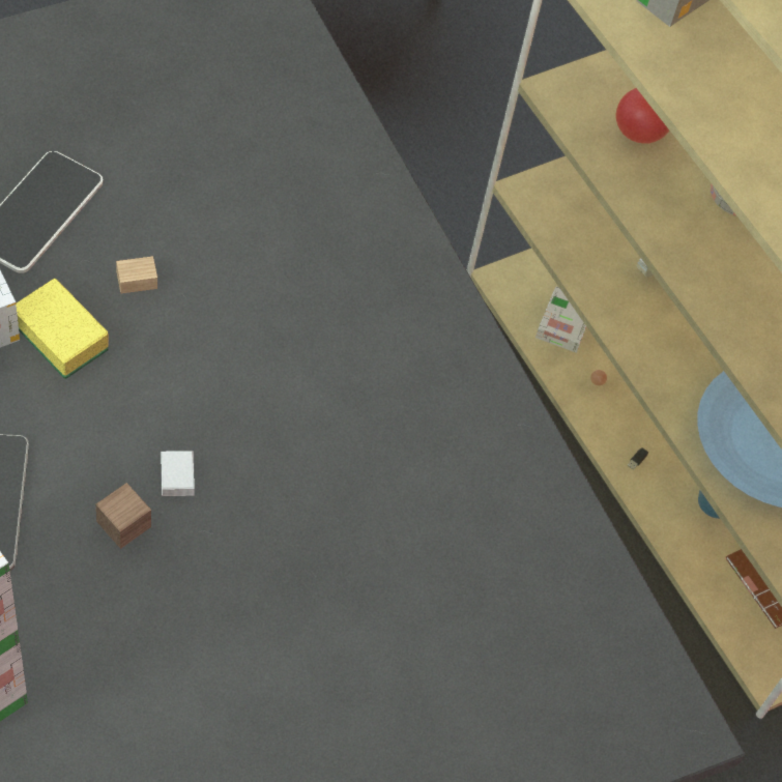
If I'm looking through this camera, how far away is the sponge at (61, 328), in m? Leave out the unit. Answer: 1.9
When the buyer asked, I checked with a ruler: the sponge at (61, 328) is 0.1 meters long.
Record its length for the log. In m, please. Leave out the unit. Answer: 0.1
